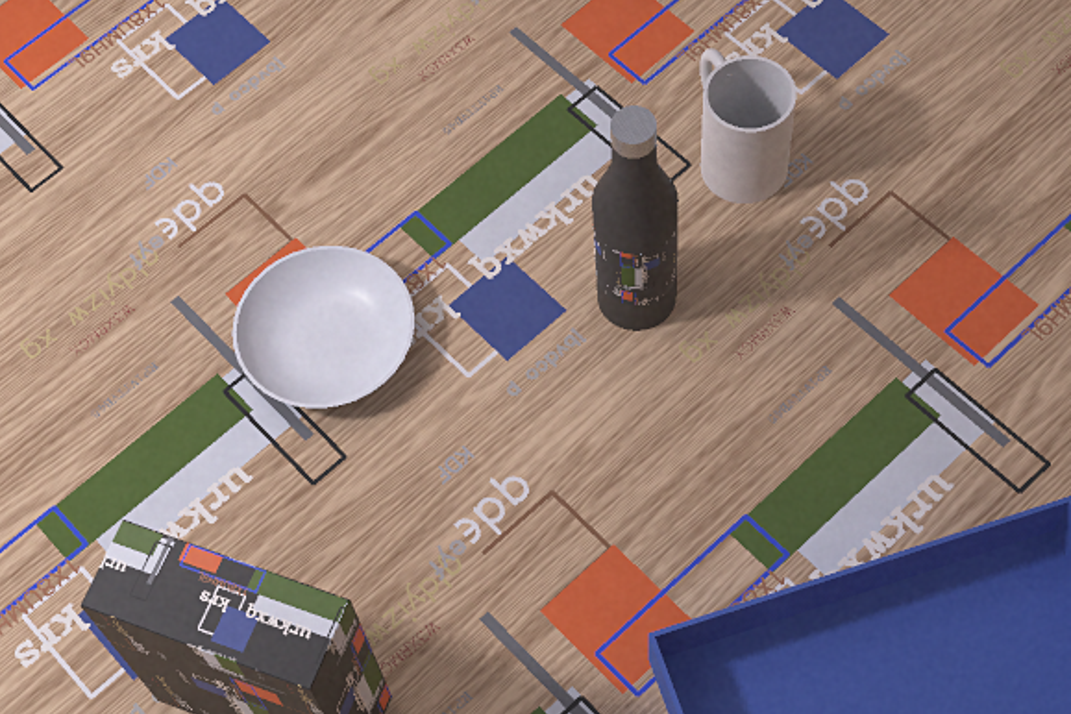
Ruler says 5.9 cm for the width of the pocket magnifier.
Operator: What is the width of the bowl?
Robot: 13.6 cm.
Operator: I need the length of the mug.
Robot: 11.4 cm.
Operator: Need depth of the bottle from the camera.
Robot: 128.1 cm.
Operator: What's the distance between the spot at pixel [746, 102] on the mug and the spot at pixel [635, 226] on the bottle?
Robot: 21.8 cm.
